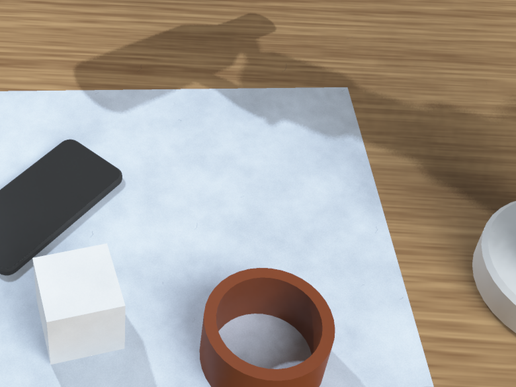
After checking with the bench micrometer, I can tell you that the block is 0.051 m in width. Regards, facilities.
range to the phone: 0.675 m.
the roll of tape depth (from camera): 0.608 m.
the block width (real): 0.051 m.
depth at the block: 0.567 m.
